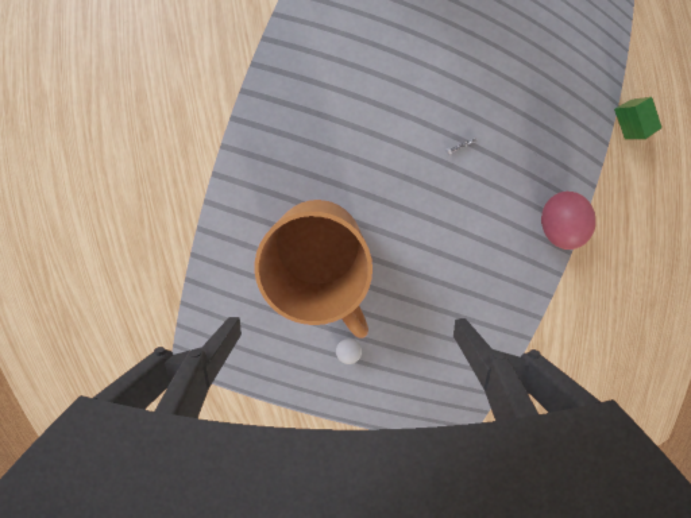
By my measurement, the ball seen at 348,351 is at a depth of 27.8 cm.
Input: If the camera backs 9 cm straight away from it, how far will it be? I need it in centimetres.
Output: 36.8 cm.
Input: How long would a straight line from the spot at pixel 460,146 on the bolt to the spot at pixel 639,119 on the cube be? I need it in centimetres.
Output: 18.6 cm.
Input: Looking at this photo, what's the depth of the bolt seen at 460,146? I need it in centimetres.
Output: 25.6 cm.
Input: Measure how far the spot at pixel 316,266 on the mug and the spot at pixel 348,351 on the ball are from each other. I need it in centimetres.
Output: 7.4 cm.
